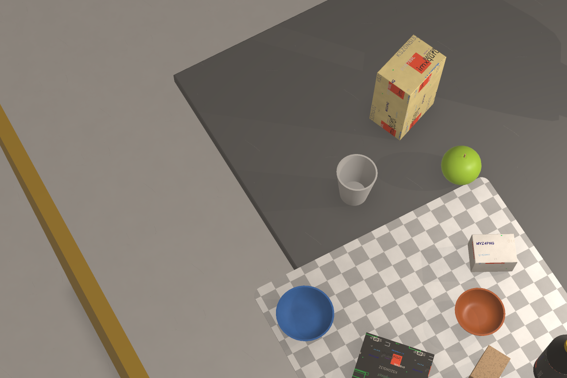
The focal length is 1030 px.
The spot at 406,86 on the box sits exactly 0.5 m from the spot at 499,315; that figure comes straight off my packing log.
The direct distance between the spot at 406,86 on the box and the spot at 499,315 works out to 0.5 m.
